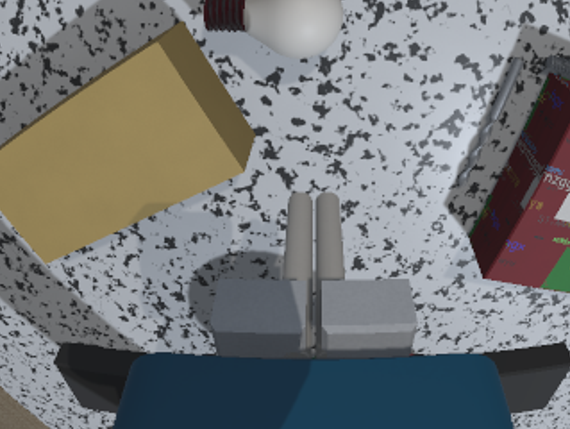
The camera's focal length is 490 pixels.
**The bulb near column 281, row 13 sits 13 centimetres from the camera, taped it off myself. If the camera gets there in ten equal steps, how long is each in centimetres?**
1.3

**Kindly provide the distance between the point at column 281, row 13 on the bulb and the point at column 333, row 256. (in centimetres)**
7.4

